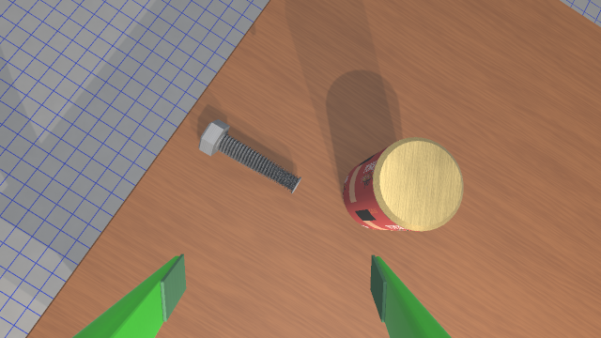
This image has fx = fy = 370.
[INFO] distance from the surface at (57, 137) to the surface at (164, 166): 819 mm
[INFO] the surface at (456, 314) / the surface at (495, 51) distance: 303 mm
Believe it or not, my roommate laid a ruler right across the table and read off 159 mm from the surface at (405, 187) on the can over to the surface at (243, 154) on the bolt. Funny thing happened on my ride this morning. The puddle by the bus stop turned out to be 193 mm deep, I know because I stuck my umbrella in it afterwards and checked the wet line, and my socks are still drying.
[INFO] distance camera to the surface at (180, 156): 374 mm
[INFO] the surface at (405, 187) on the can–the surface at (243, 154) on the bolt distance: 159 mm
